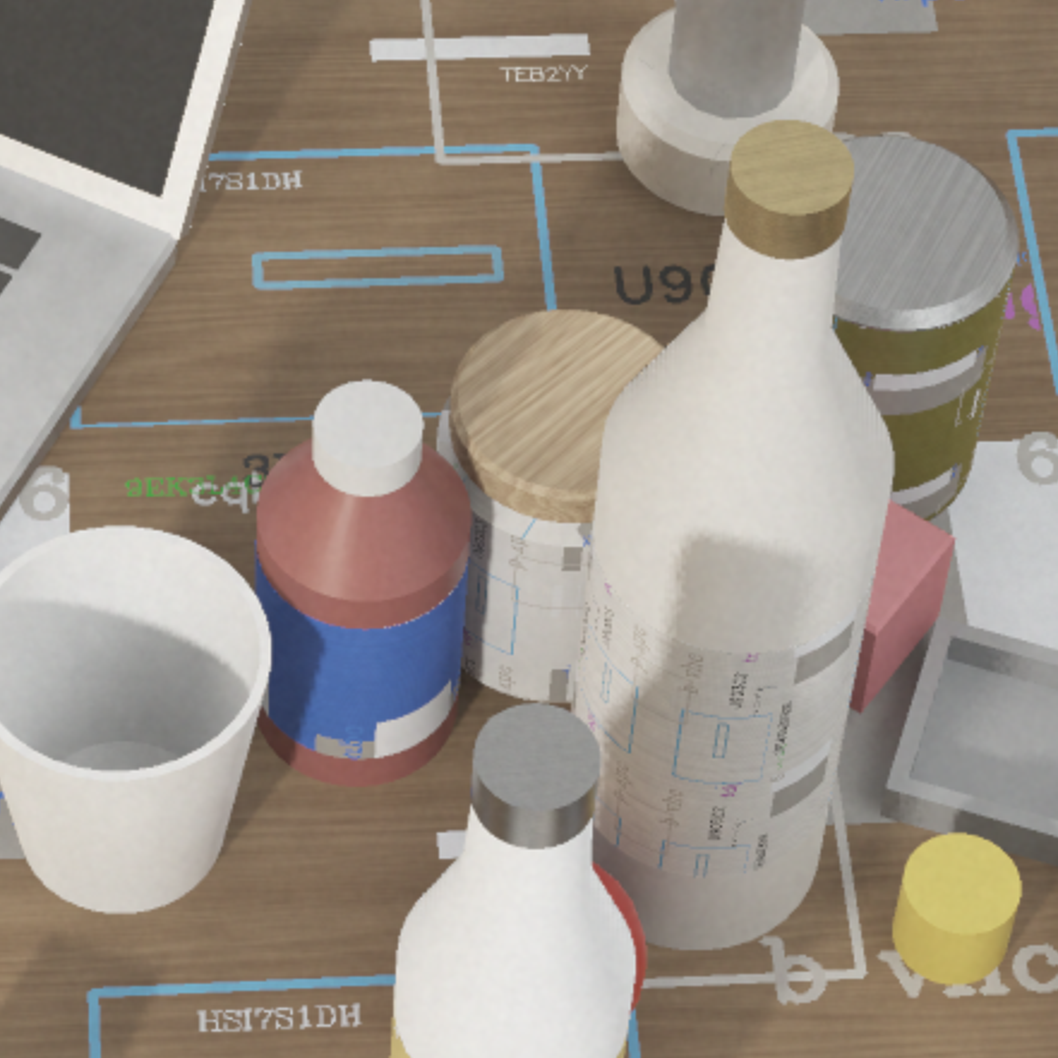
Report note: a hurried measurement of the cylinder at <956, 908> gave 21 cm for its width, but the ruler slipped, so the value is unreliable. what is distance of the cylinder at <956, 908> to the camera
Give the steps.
Actual size ≈ 3.2 cm
Edge pixels: (901, 895), (1012, 923)
Size in pixels = sqrt((1012 - 901)^2 + (923 - 895)^2) = 114 px
Focal length ≈ 4660 px
Depth = focal length * actual size / size in pixels = 4660 * 3.2 / 114 = 130.8 cm
